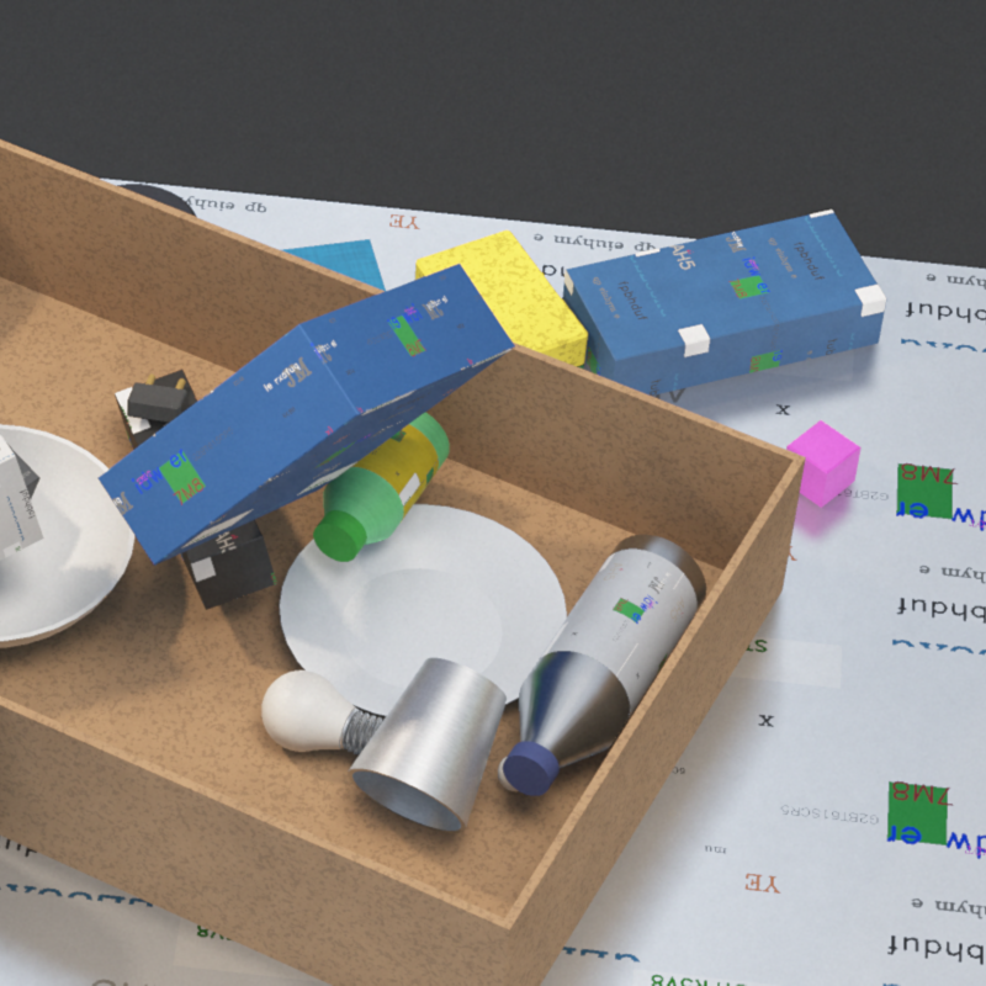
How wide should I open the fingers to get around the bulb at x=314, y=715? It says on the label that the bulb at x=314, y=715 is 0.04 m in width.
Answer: 0.04 m
